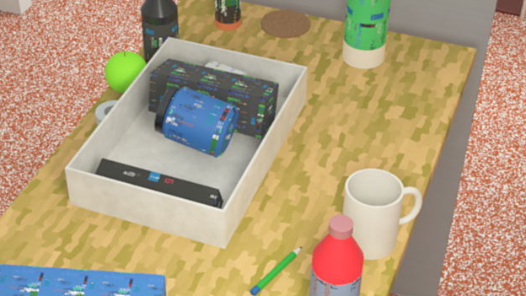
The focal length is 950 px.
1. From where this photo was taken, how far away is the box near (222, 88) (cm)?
155 centimetres.
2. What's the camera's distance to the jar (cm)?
146 centimetres.
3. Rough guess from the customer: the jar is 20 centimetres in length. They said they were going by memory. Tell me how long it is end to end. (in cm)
12 centimetres.
